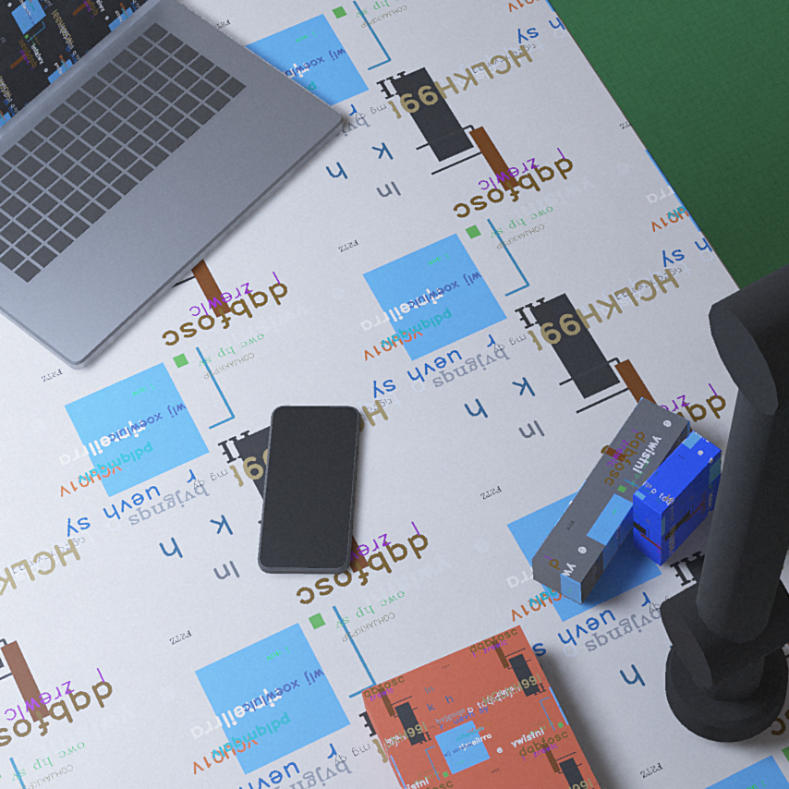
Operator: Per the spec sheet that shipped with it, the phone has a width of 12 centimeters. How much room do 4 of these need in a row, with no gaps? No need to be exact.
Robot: 48 centimeters
